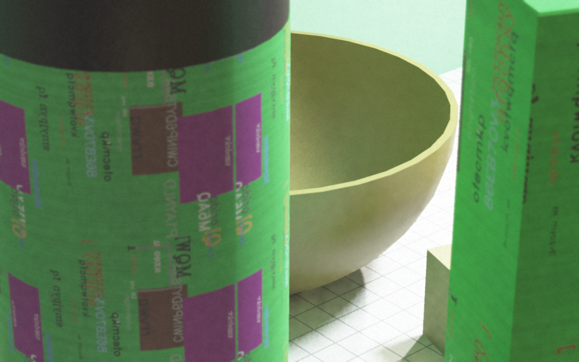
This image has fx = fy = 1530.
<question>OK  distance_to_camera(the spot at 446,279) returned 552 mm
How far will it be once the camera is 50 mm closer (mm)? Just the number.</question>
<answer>502</answer>
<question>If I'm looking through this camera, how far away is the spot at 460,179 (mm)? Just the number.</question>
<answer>414</answer>
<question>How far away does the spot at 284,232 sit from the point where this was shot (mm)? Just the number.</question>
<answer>452</answer>
